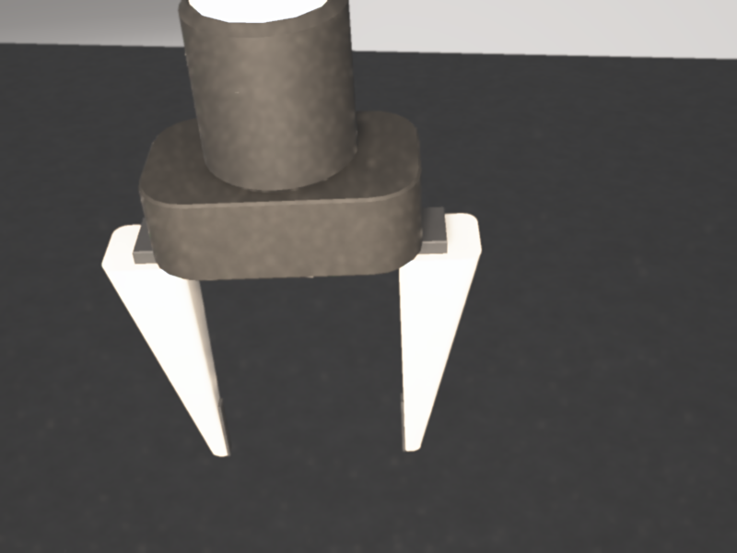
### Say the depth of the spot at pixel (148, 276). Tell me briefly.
About 0.36 m from the camera.

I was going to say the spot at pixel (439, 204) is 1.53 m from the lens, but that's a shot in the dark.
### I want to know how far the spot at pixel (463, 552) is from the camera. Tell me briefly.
Looks like 1.8 m.

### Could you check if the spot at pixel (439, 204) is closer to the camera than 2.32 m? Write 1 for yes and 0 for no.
0

